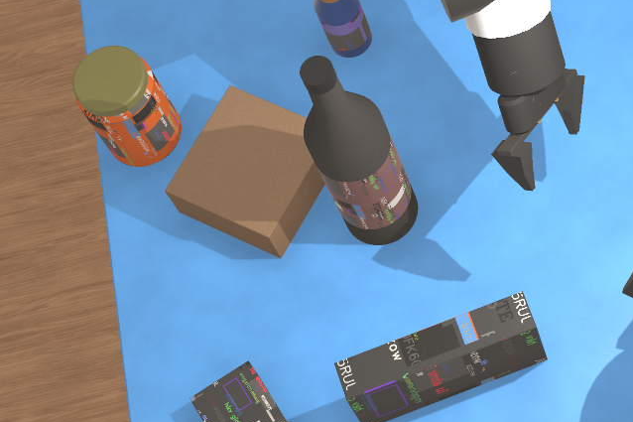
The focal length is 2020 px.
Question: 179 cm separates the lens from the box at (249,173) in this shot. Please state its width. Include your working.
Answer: Distance from the camera ≈ 179.0 cm (given)
Edges: (197, 138), (312, 206)
Span in pixels = √((312 − 197)² + (206 − 138)²) = 134 px
True span = distance from the camera × span in pixels ÷ focal length = 179.0 × 134 ÷ 2020 = 11.9 cm
